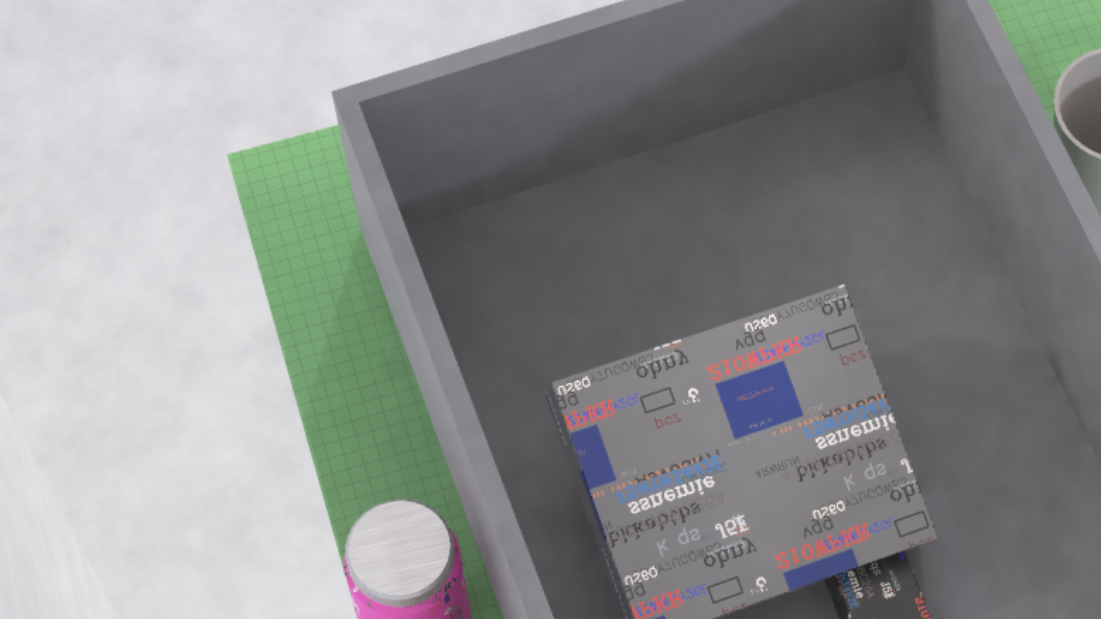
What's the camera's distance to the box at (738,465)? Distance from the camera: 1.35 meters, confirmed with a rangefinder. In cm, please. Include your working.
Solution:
Distance ≈ 135.0 cm (from the question)
So the depth is 135.0 cm.
